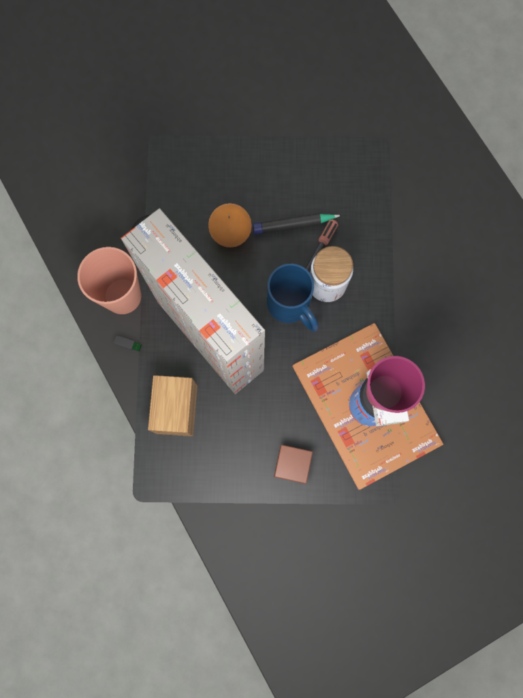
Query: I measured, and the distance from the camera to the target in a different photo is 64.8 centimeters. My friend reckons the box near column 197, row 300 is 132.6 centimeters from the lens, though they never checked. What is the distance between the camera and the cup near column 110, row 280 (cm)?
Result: 107.9 centimetres
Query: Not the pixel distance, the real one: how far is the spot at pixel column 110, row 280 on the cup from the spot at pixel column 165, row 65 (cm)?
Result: 40.1 centimetres
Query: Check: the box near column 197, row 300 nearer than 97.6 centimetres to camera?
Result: yes
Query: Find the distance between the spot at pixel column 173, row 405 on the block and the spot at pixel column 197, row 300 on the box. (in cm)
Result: 23.8 centimetres
